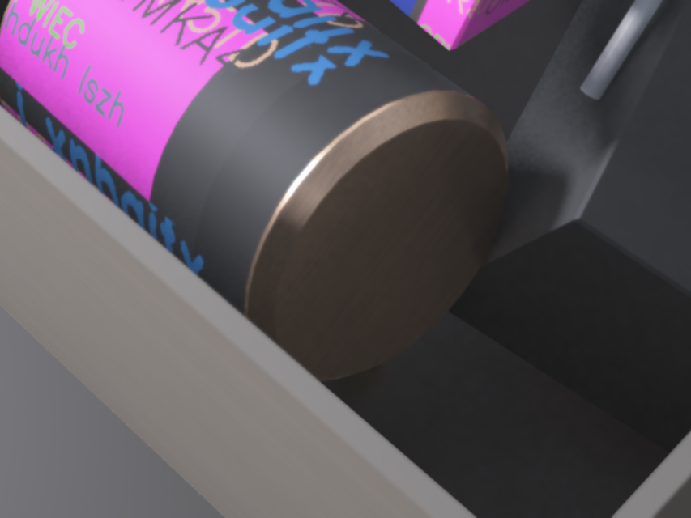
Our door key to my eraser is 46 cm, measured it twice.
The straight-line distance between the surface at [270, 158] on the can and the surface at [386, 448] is 9.6 cm.
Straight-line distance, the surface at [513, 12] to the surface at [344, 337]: 22.2 cm.
